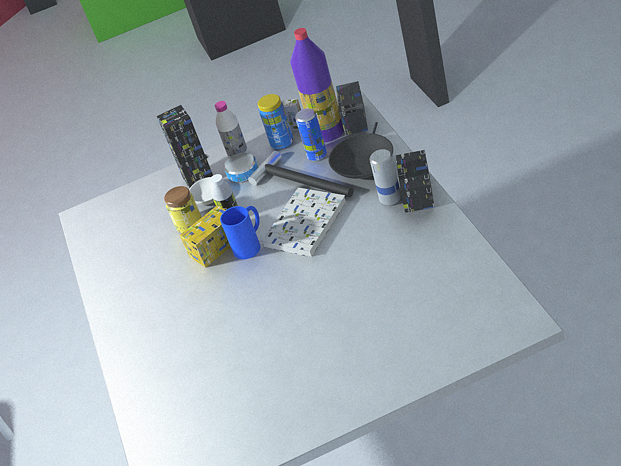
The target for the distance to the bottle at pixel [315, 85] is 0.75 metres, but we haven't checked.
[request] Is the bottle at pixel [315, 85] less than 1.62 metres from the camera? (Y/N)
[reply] N
